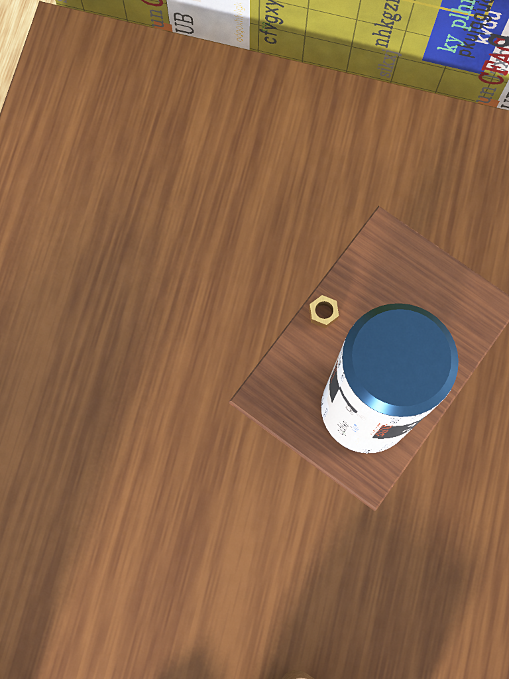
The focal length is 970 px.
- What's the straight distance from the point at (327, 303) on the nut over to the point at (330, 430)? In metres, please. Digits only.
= 0.077
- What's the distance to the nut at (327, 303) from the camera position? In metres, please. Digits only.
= 0.579
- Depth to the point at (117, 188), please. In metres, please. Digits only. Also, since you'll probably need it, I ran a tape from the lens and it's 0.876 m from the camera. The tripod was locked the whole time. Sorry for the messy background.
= 0.876
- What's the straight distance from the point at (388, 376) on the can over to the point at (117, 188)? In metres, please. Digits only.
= 0.499
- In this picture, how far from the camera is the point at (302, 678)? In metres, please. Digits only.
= 0.711
